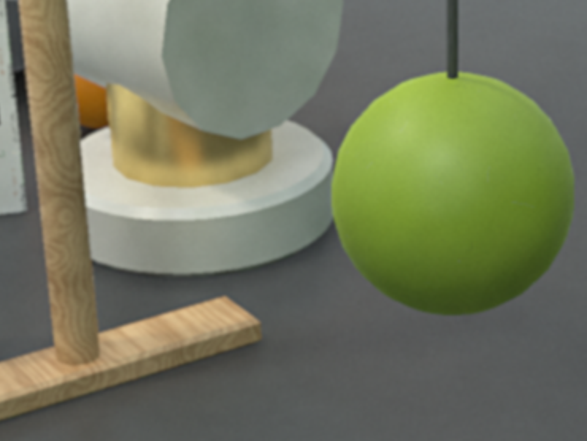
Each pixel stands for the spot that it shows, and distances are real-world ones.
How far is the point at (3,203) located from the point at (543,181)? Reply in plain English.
Roughly 0.52 m.
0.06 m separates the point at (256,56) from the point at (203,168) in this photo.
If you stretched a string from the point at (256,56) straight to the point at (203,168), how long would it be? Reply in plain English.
0.06 m
